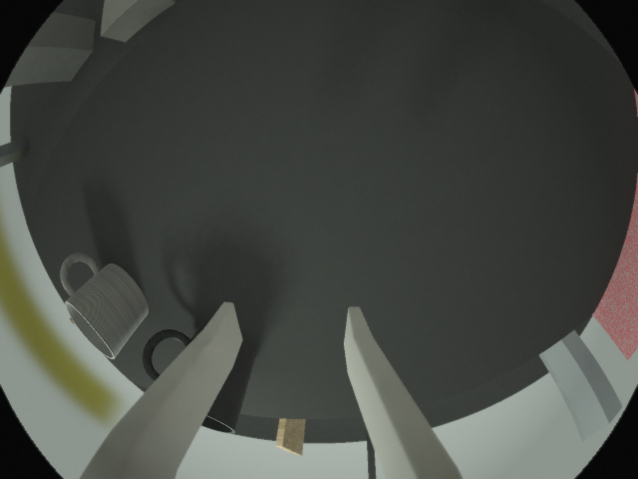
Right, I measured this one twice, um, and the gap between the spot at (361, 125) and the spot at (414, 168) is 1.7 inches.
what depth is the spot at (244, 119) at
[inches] About 4.6 inches.
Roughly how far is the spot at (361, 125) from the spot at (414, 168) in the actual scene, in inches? 1.7 inches.
